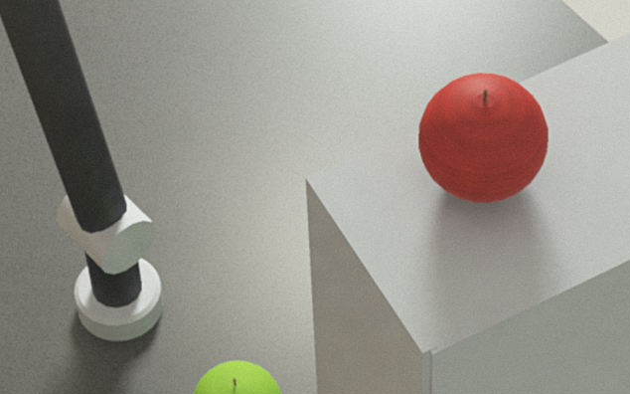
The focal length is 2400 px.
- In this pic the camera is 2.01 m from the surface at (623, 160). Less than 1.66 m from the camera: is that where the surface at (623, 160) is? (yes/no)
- No.
